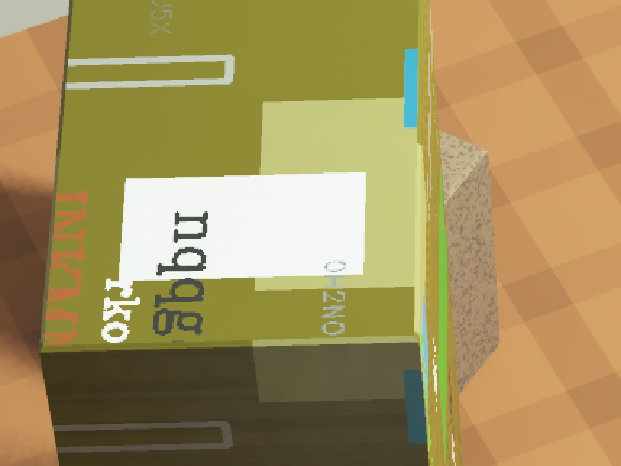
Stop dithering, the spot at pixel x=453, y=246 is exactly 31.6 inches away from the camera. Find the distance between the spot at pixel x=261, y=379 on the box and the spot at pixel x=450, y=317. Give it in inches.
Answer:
4.6 inches
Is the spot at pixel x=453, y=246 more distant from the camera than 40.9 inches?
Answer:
no
